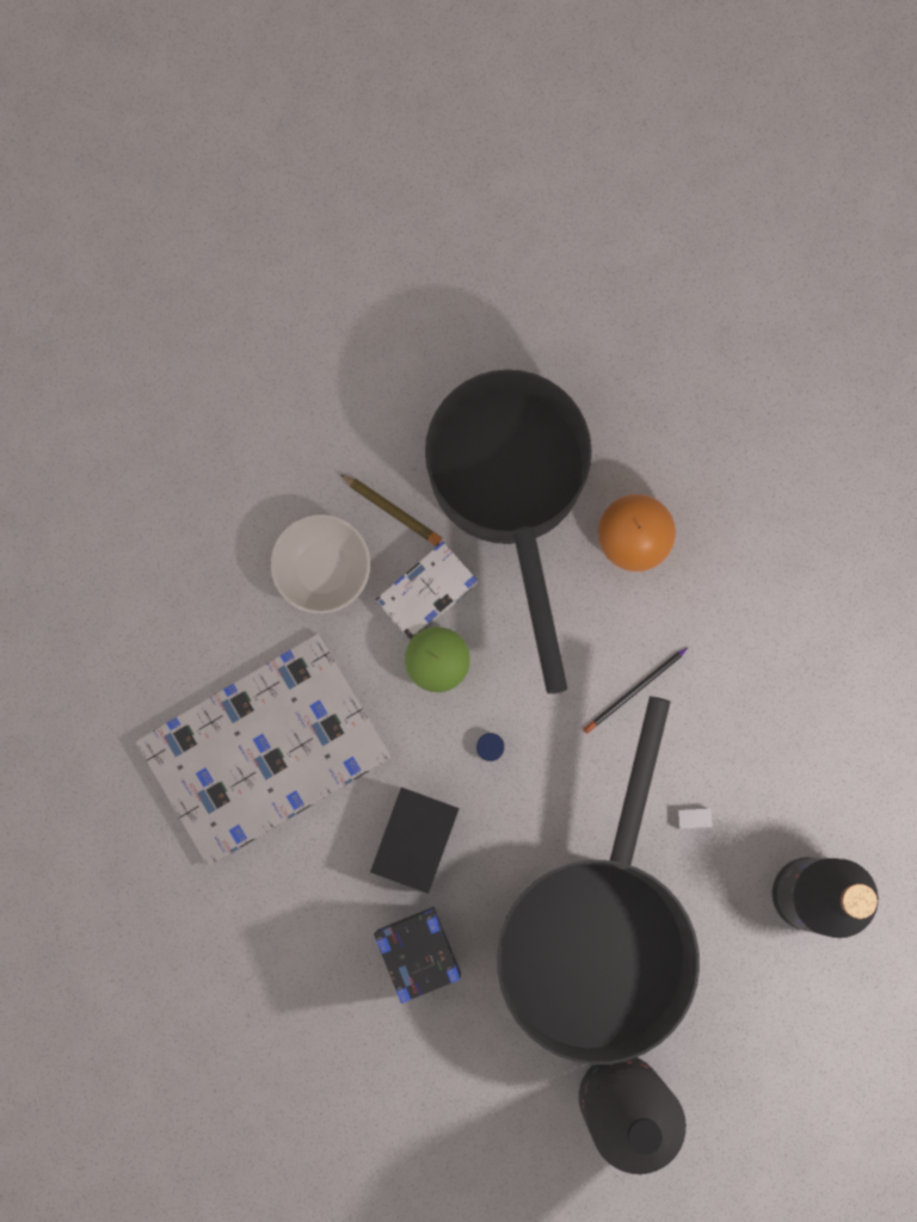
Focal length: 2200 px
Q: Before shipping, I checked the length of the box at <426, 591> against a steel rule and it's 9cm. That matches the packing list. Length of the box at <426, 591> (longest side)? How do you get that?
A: Physical size ≈ 9.0 cm (given)
No estimate is needed, so the answer is 9.0 cm.
